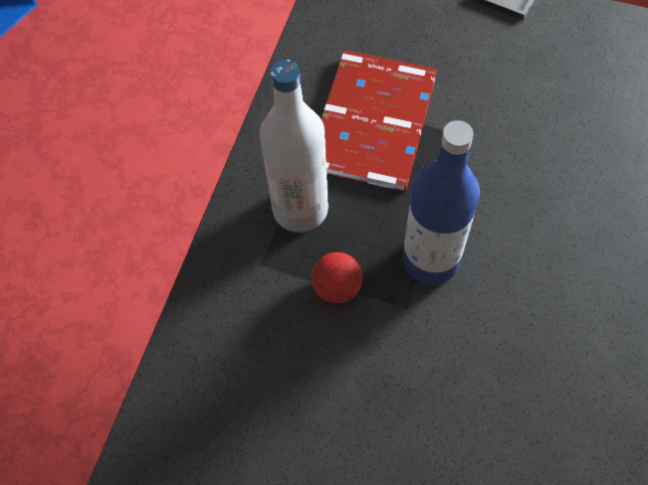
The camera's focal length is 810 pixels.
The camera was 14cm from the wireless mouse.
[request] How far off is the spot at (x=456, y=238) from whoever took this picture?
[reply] Around 93.4cm
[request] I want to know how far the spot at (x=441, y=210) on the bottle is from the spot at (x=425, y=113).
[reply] Around 31.4cm
